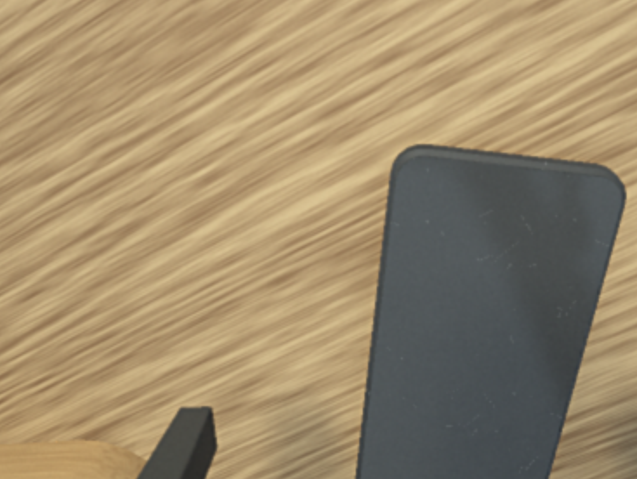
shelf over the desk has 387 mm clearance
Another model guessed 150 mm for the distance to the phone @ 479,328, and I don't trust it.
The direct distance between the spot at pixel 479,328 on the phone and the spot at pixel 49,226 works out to 143 mm.
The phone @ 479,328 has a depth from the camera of 192 mm.
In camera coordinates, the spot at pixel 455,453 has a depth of 217 mm.
